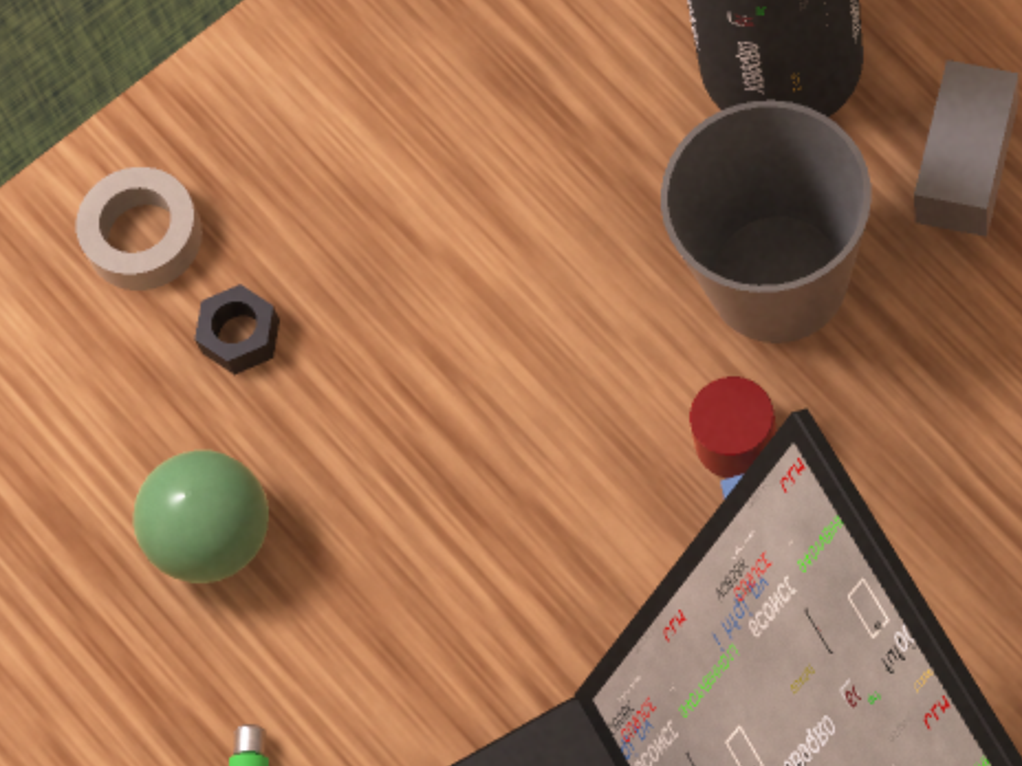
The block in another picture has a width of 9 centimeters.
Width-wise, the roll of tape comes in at 5 centimeters.
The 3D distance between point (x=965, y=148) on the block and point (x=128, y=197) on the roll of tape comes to 38 centimeters.
